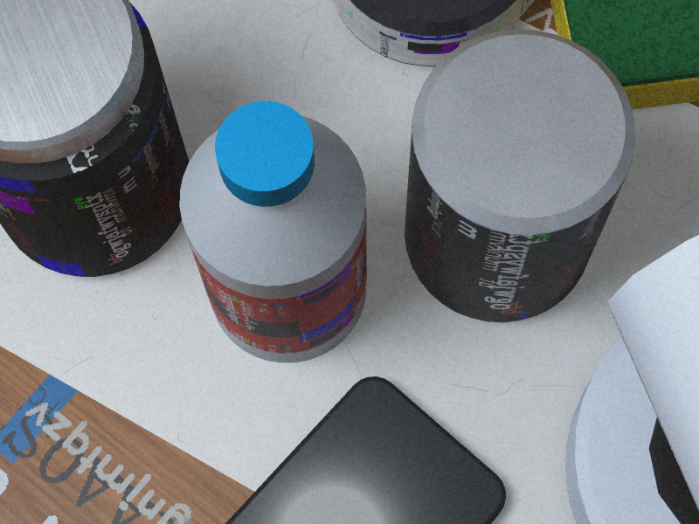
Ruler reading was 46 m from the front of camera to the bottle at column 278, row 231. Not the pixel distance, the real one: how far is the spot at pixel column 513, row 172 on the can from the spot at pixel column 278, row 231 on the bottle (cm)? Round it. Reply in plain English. It comes to 8 centimetres.
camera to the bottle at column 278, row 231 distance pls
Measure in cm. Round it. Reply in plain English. 46 m can't be right. It looks like about 46 centimetres.
